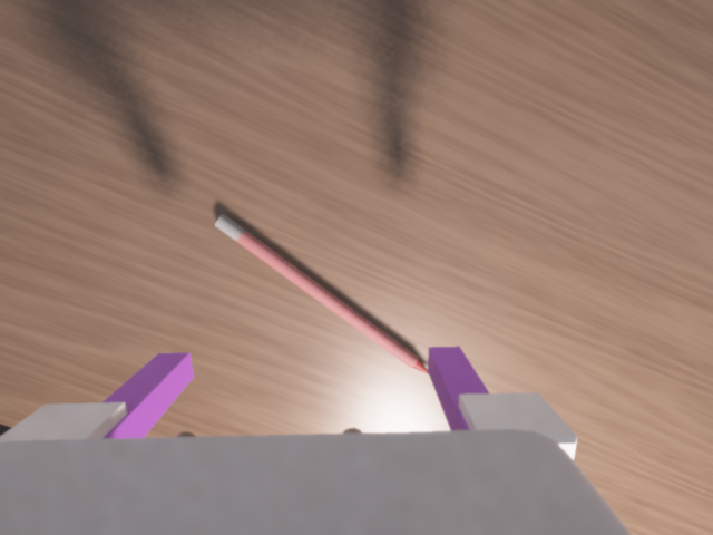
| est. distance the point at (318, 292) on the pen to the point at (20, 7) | 18.8 centimeters |
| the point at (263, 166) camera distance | 16.8 centimeters |
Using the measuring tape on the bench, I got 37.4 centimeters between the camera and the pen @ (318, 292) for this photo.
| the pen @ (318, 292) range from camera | 37.4 centimeters |
